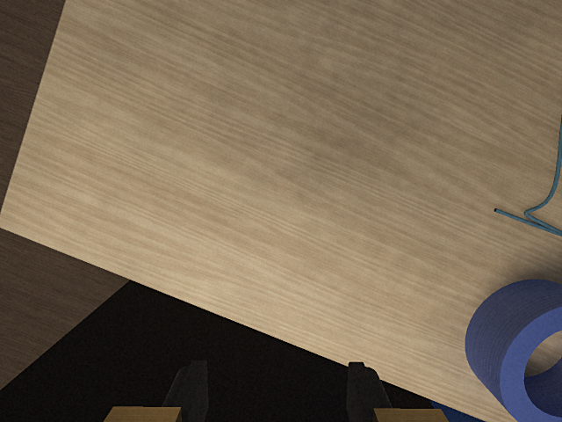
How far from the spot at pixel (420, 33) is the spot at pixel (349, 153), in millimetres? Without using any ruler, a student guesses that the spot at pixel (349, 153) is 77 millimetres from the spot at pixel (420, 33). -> 104 millimetres
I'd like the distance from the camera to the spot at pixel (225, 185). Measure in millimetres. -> 276 millimetres
